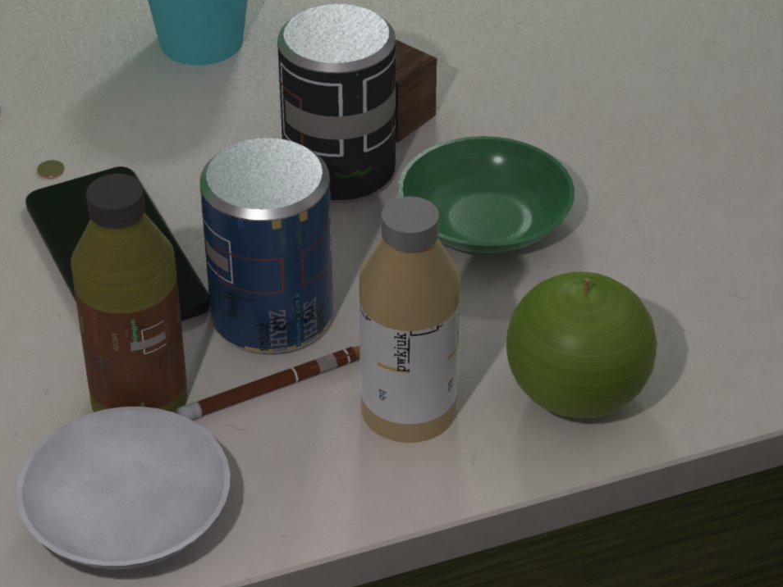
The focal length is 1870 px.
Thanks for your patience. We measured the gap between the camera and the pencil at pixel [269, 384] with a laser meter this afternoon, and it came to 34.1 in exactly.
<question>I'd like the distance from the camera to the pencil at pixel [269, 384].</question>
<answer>34.1 in</answer>
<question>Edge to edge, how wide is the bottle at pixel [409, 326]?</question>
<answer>1.7 in</answer>
